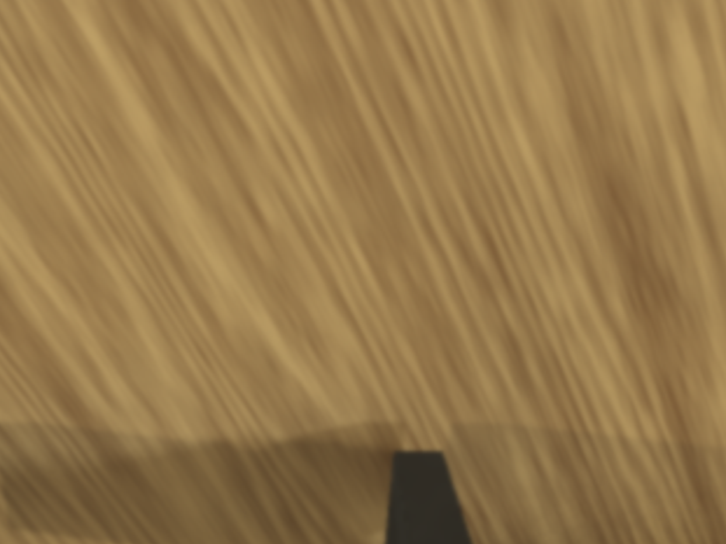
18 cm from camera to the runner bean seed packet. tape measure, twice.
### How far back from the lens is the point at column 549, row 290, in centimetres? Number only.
14.5

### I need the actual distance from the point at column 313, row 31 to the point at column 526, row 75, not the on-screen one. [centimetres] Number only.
2.6

